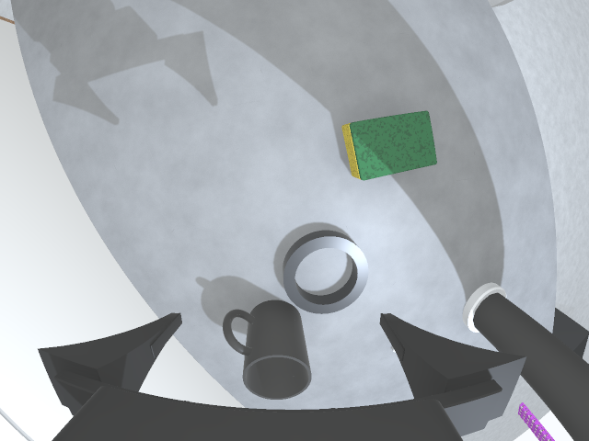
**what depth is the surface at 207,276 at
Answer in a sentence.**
Relative to the camera, the surface at 207,276 sits at a depth of 34.1 centimetres.

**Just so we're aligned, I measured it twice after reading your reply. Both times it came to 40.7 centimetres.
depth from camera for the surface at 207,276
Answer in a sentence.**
The camera depth at the surface at 207,276 is 40.7 centimetres.

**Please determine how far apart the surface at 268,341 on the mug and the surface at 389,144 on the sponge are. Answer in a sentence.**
Between the surface at 268,341 on the mug and the surface at 389,144 on the sponge, the distance is 28.9 centimetres.

